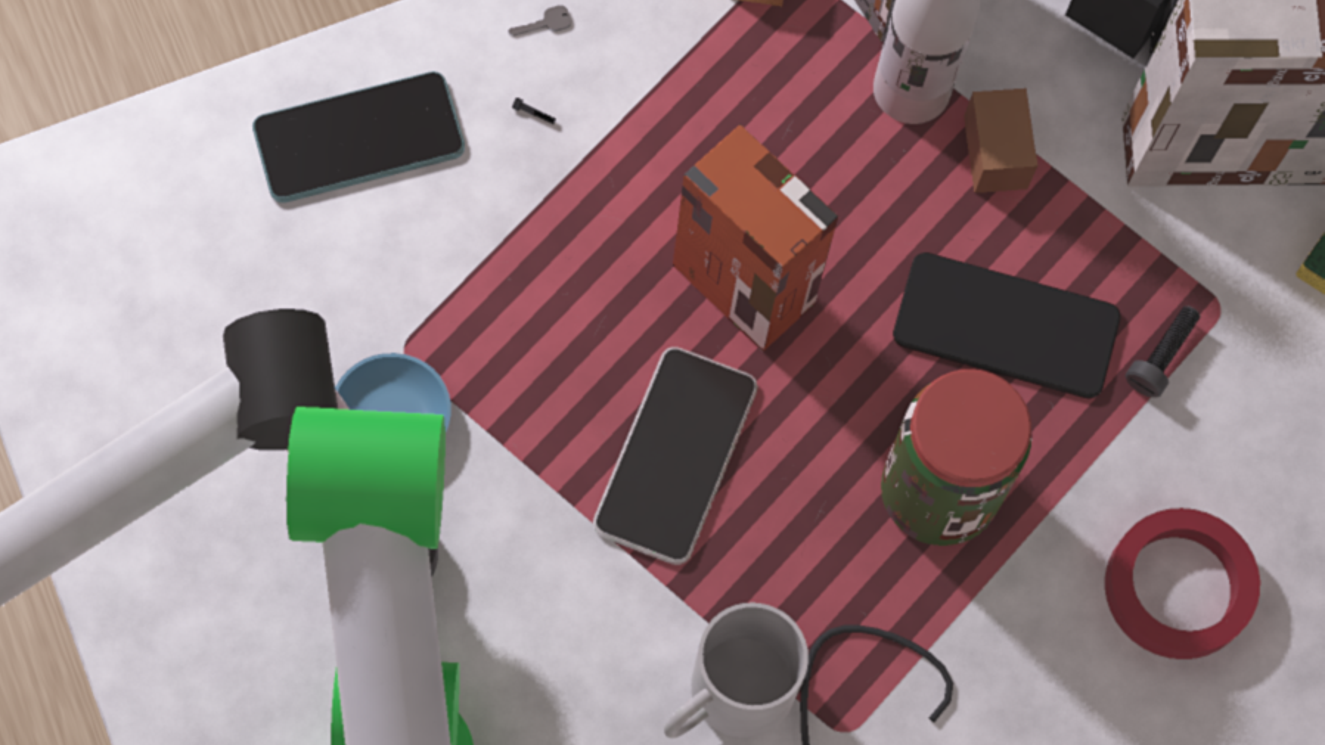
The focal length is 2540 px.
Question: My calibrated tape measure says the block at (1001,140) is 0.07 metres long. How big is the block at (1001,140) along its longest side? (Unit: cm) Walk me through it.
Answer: True size = 7.0 cm, as given
Answer: 7.0 cm
